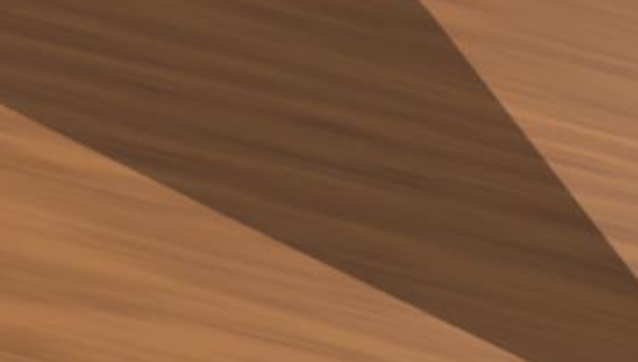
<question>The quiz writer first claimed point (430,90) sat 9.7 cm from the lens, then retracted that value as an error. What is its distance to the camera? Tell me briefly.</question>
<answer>Looks like 10.8 cm.</answer>
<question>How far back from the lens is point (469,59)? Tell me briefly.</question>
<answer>Around 10.7 cm.</answer>
